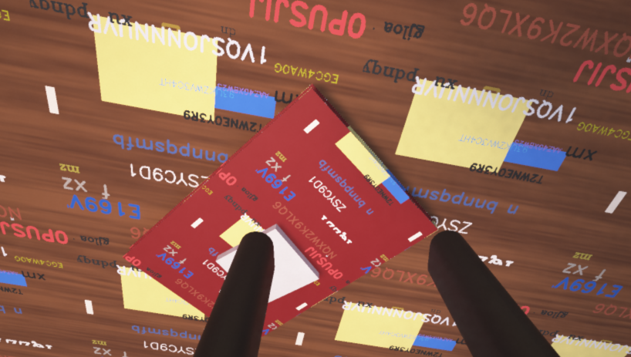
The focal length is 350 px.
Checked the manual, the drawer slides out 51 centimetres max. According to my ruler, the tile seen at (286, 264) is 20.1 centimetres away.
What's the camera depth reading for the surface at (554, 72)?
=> 16.1 centimetres
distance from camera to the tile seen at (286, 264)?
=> 20.1 centimetres
